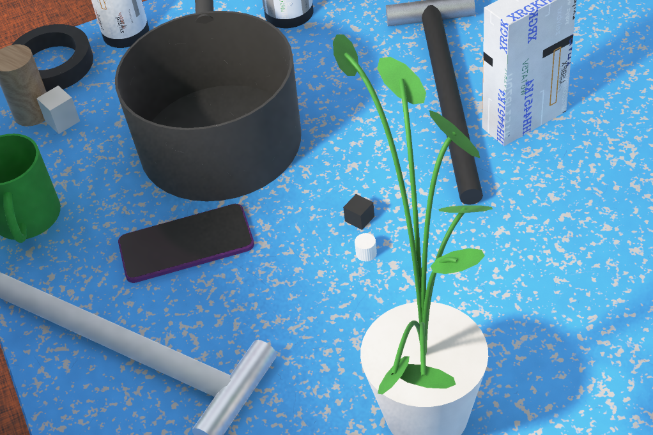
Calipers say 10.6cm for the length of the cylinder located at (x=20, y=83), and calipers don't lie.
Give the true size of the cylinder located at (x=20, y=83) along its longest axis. 10.6cm
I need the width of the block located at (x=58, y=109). 4.3cm
